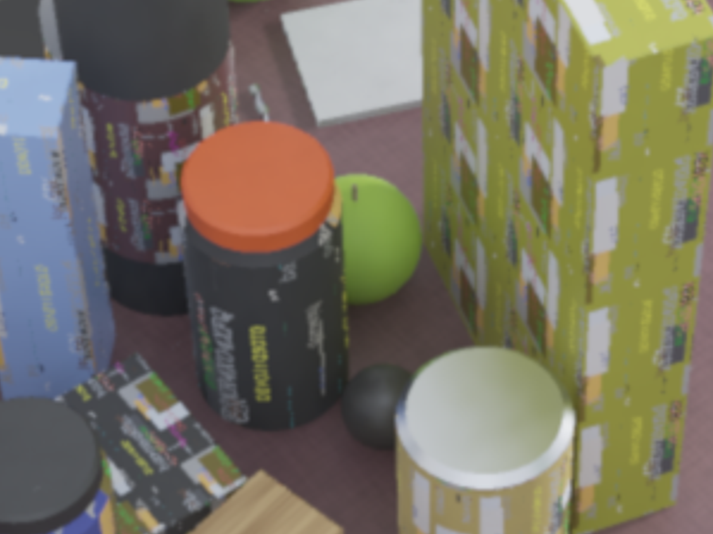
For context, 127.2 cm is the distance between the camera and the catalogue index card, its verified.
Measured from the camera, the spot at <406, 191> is 139.1 cm away.
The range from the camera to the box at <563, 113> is 108 cm.
